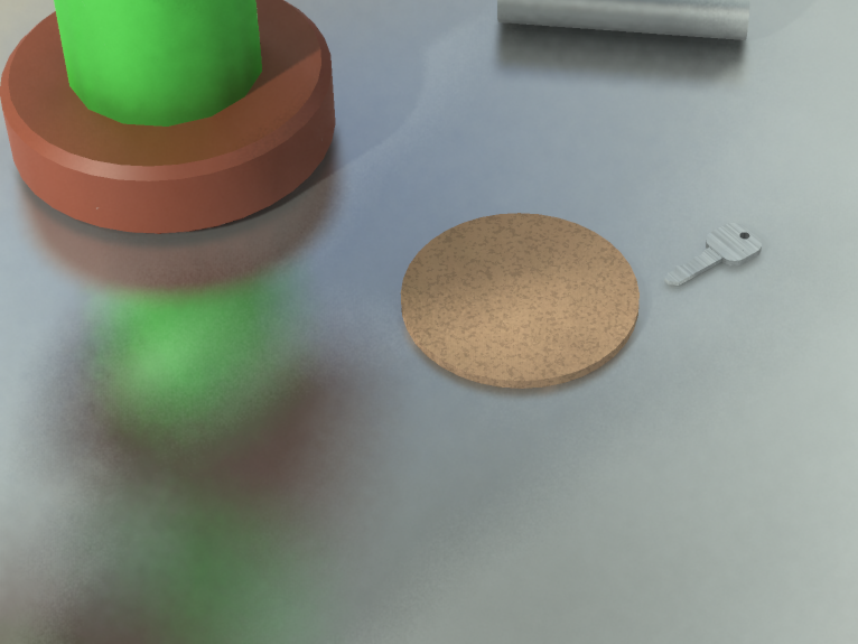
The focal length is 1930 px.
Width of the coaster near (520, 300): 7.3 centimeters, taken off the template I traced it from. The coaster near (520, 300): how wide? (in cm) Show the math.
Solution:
Actual size ≈ 7.3 cm, as given
There's nothing to calculate: the width is 7.3 cm.
